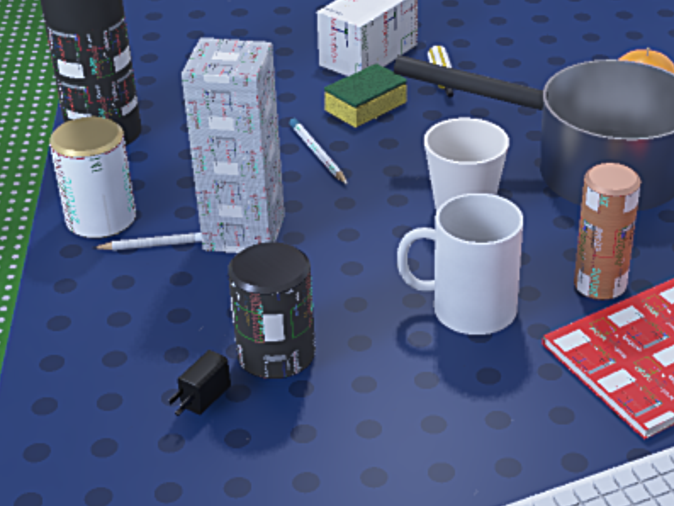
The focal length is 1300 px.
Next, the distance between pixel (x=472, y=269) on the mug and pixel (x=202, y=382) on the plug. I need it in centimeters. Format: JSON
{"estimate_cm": 26.8}
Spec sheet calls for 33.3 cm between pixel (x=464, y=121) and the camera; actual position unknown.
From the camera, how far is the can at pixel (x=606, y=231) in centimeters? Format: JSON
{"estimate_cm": 123.1}
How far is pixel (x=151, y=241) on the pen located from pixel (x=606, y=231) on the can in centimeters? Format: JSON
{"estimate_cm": 47.4}
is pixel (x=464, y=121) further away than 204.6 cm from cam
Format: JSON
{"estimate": false}
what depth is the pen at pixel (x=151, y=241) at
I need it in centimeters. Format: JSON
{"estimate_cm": 137.6}
